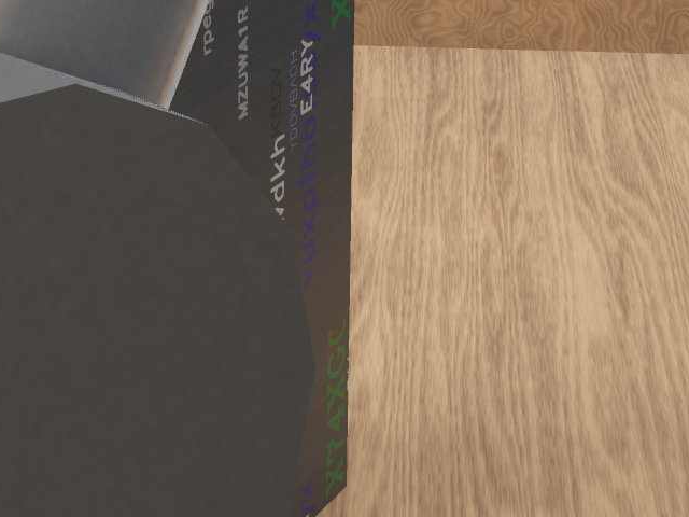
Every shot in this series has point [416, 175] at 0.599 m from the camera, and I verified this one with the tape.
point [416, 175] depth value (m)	0.599
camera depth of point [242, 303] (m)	0.205
